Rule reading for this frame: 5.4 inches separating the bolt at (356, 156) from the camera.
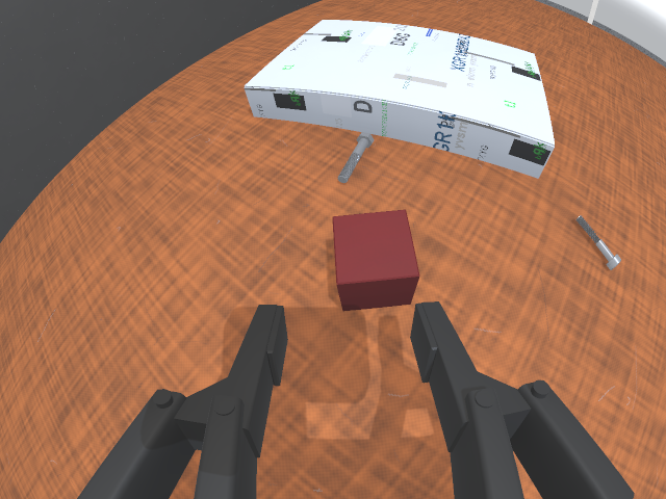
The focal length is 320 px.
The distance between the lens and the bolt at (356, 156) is 5.4 inches.
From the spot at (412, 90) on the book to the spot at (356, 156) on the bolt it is 1.7 inches.
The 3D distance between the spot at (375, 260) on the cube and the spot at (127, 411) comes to 4.3 inches.
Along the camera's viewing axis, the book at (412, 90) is 5.3 inches out.
